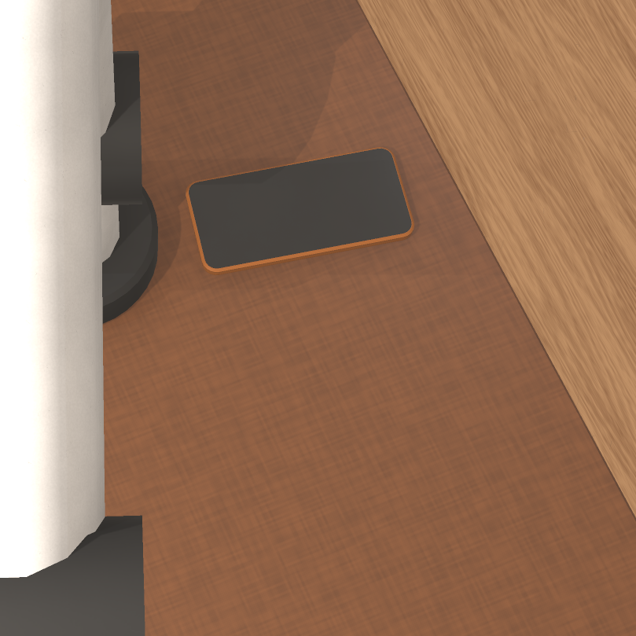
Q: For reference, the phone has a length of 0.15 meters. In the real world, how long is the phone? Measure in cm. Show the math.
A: Actual size = 15.0 cm (from the question)
So the length is 15.0 cm.
